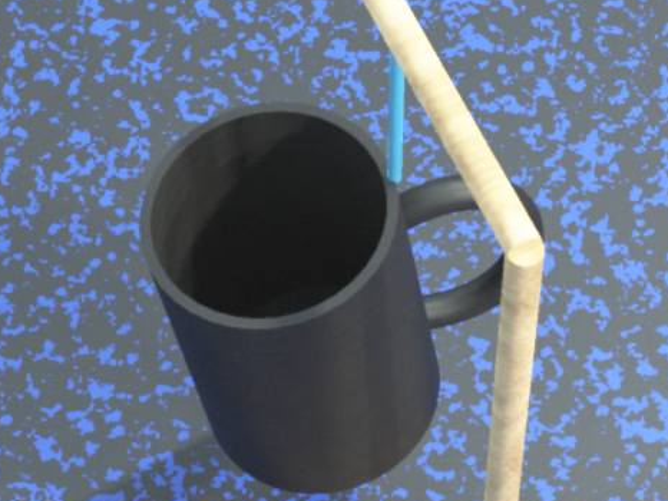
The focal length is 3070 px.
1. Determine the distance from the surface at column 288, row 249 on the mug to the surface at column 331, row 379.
~75 mm.
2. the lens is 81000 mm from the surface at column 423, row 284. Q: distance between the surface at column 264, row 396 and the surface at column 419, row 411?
~61 mm.
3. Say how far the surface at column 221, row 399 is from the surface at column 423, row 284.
~151 mm.
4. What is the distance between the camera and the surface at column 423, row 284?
I think there's been a mix-up: it looks like 968 mm, not 81000 mm.
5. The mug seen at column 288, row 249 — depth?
~877 mm.
